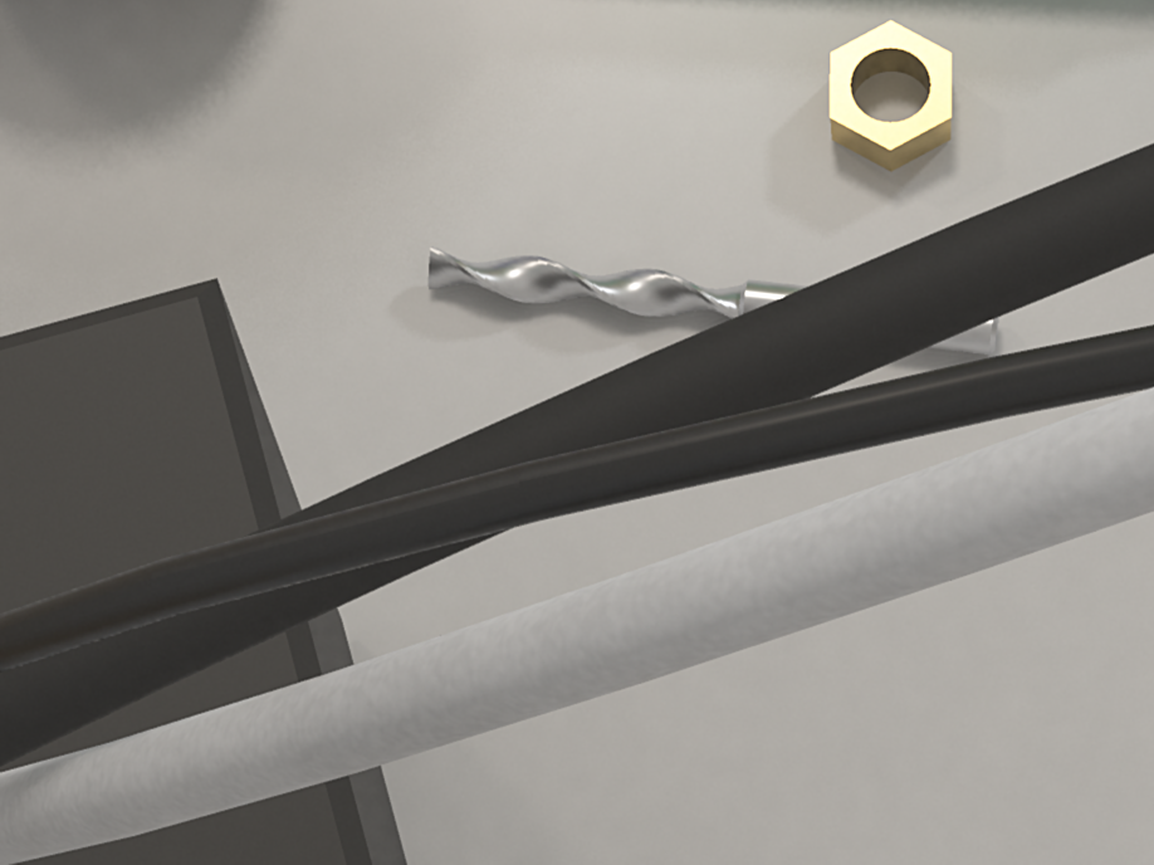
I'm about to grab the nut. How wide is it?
1.3 cm.
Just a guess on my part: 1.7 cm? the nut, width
1.3 cm.
